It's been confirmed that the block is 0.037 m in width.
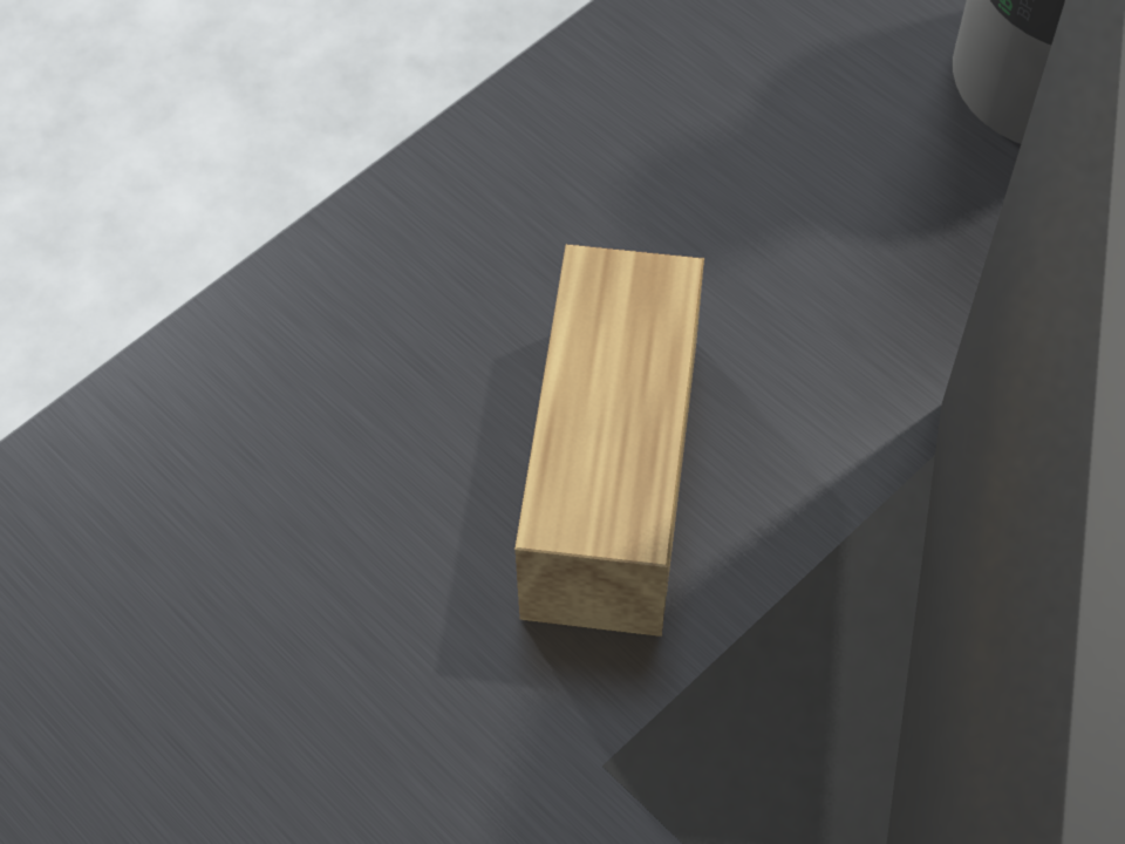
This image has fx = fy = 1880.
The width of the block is 0.037 m.
